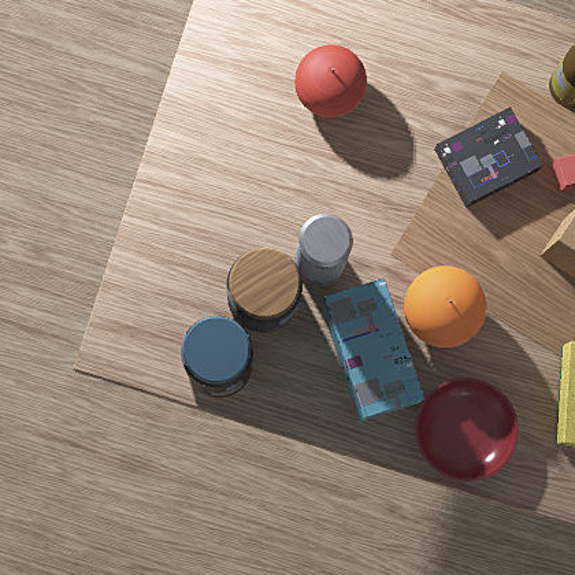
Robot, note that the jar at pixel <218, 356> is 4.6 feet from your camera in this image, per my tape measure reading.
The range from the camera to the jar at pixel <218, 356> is 4.6 feet.
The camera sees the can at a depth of 4.7 feet.
